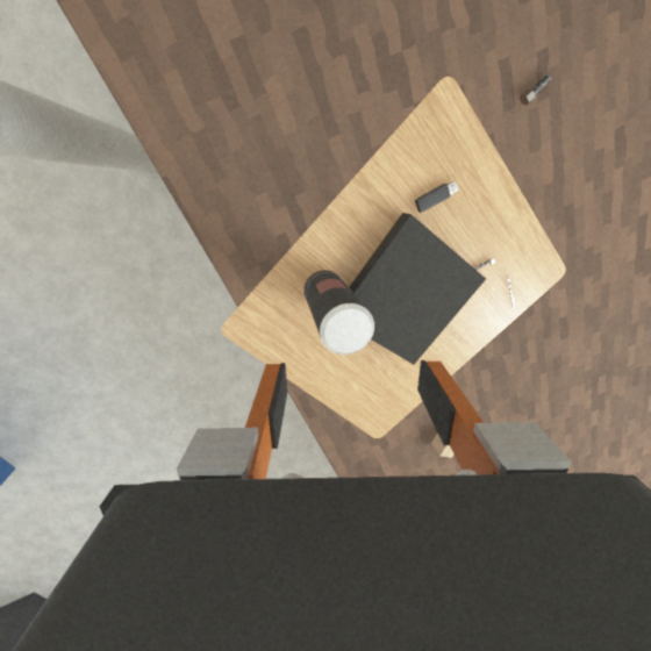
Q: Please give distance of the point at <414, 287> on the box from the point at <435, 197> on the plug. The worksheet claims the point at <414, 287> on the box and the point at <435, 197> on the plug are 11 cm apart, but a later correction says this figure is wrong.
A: 11.2 cm
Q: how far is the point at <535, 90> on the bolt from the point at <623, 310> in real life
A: 39.9 cm
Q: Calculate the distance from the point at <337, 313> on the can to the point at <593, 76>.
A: 42.2 cm
